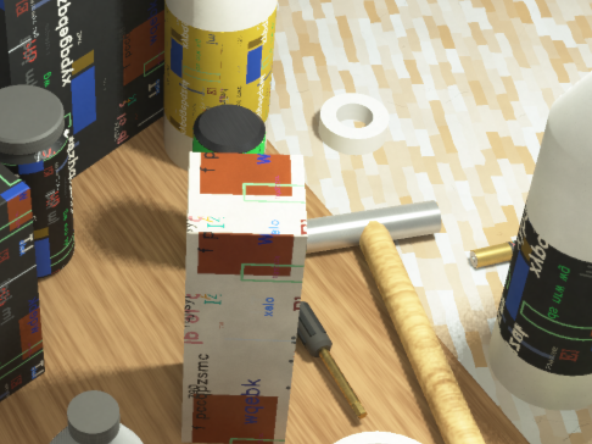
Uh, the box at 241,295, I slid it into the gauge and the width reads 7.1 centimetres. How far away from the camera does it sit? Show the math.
Actual size ≈ 7.1 cm (your figure)
Edges: (186, 297), (300, 300)
Size in the image = √((300 − 186)² + (300 − 297)²) = 114 px
Focal length ≈ 1410 px
Distance from the camera = focal length × actual size ÷ size in the image = 1410 × 7.1 ÷ 114 = 87.8 cm
